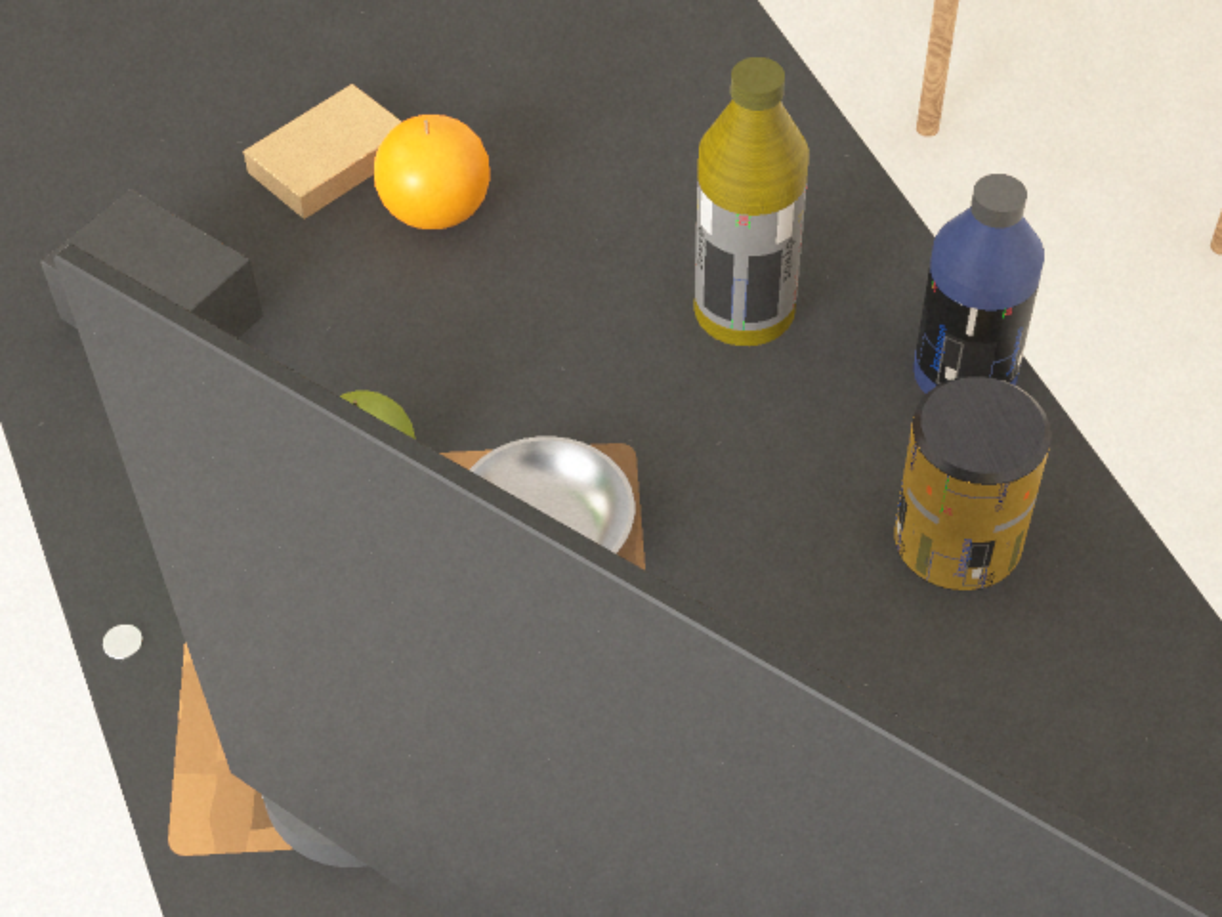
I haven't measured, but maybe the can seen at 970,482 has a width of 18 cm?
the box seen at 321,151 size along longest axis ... 9.8 cm
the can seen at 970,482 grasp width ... 7.1 cm
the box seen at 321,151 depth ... 133.9 cm
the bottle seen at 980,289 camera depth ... 113.9 cm
